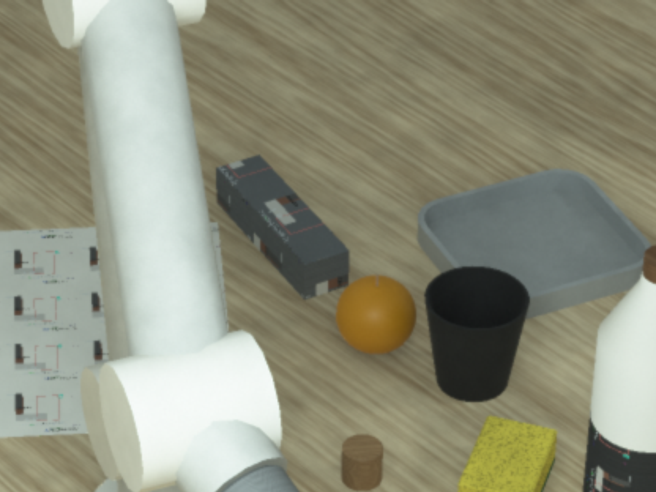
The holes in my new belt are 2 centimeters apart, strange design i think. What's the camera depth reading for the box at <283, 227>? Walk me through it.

True size ≈ 6.0 cm
Endpoints: (257, 248), (305, 205)
Size in pixels = √((305 − 257)² + (248 − 205)²) = 64 px
Focal length ≈ 2840 px
Depth = focal length × true size / size in pixels = 2840 × 6.0 / 64 = 266.2 cm
